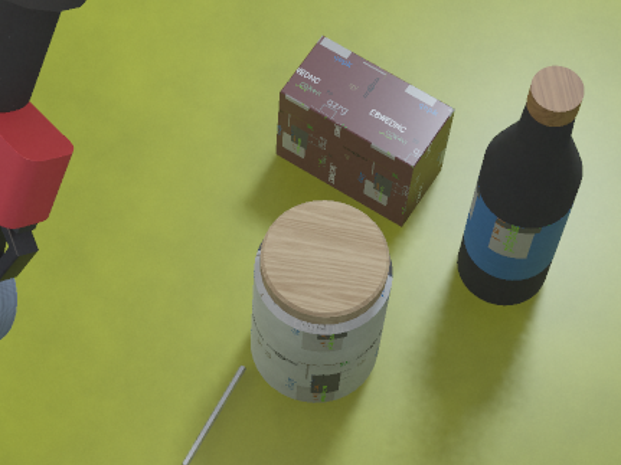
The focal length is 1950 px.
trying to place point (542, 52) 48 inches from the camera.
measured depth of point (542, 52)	54.3 inches
